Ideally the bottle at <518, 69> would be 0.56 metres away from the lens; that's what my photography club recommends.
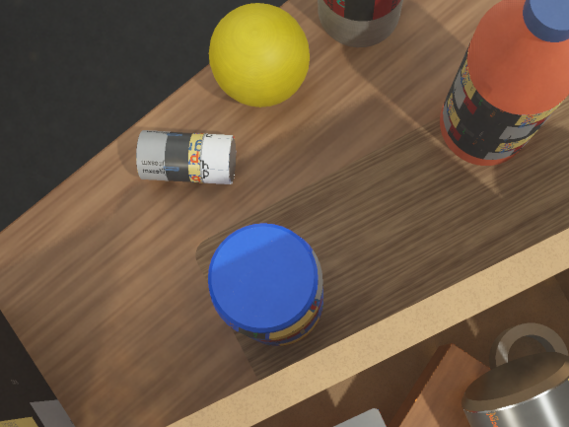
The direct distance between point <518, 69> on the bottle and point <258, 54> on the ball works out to 0.16 metres.
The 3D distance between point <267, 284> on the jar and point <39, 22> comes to 1.4 metres.
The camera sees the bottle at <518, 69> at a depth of 0.38 metres.
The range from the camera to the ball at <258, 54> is 0.47 metres.
